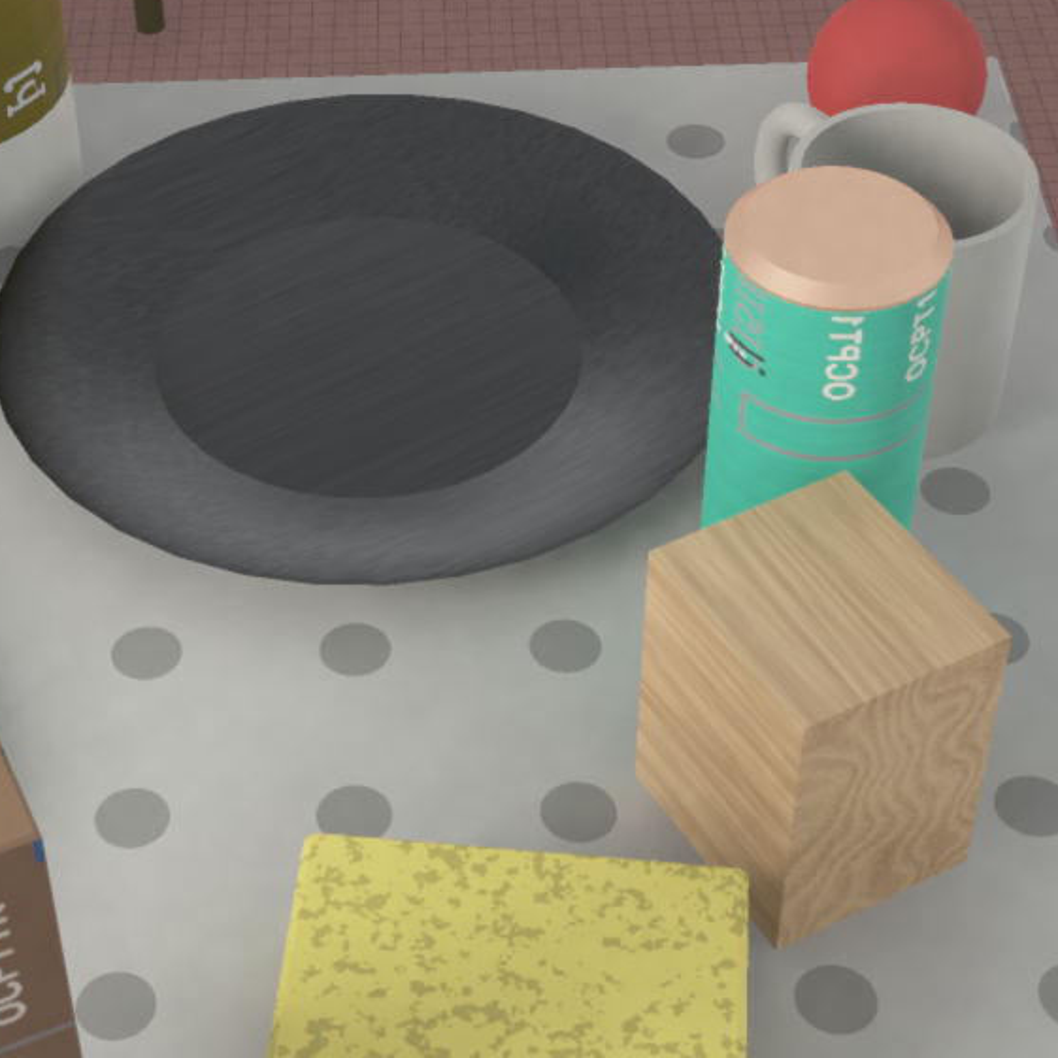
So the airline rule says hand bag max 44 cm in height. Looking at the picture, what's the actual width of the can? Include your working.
Depth ≈ 60.7 cm
Edge pixels: (715, 343), (937, 361)
Size in the image = √((937 − 715)² + (361 − 343)²) = 223 px
Focal length ≈ 2540 px
True size = depth × size in the image / focal length = 60.7 × 223 / 2540 = 5.3 cm
